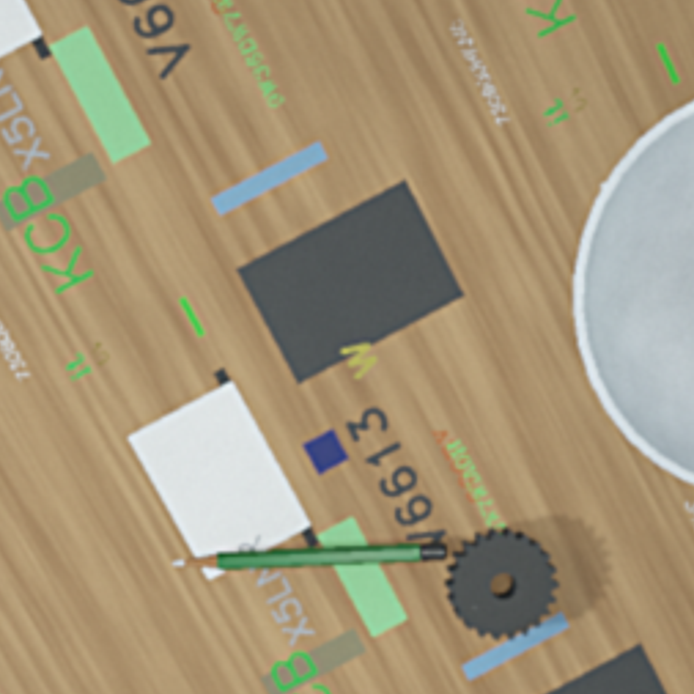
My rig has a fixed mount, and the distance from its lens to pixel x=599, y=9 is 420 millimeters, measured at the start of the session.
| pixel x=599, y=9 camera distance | 420 millimeters |
